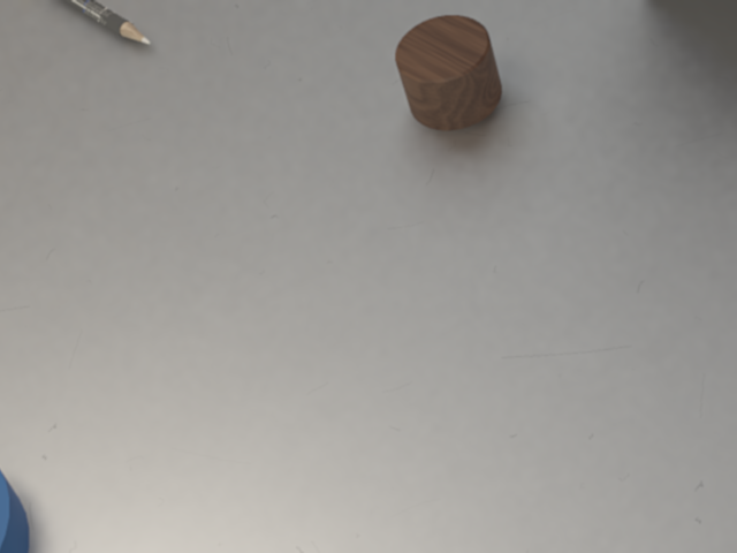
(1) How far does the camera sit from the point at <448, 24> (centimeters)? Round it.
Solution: About 94 centimeters.
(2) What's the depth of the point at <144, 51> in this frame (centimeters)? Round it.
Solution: About 103 centimeters.
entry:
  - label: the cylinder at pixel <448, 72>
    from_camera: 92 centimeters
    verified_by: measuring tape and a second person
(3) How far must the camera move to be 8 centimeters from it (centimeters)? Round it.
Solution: 84 centimeters.
